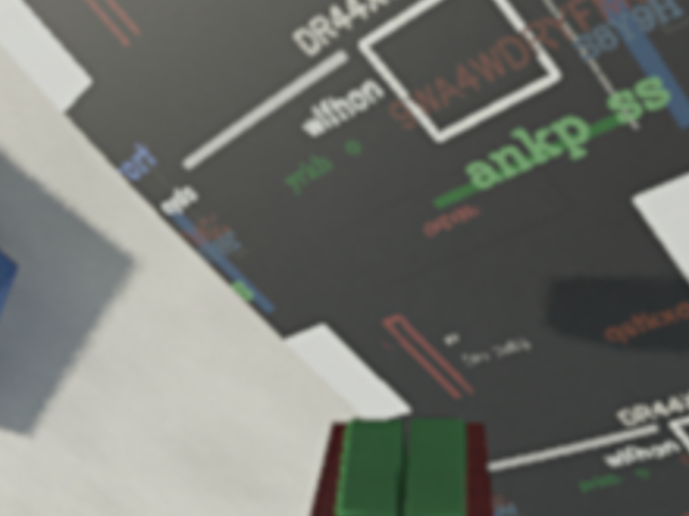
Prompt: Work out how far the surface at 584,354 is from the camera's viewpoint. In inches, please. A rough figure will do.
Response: ~5in

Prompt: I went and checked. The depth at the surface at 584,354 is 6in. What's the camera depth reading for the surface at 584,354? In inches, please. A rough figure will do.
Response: 6in

